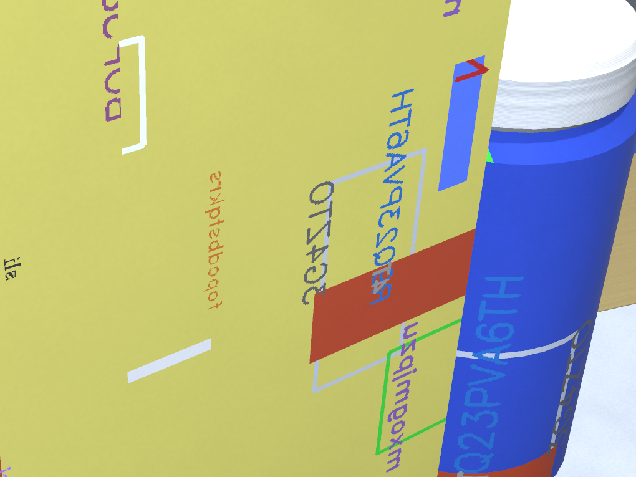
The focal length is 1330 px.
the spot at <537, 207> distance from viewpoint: 28.4 centimeters.
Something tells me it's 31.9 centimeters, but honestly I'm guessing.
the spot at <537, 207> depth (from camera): 28.4 centimeters.
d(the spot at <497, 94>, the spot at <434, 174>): 5.8 centimeters.
